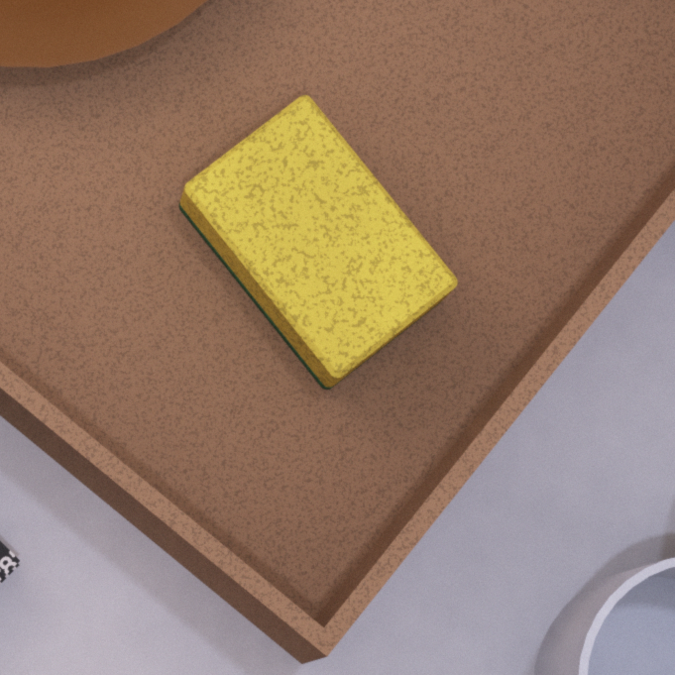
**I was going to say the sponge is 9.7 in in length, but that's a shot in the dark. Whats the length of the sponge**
3.5 in.

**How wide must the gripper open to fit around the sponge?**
2.4 in.

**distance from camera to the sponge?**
36.9 in.

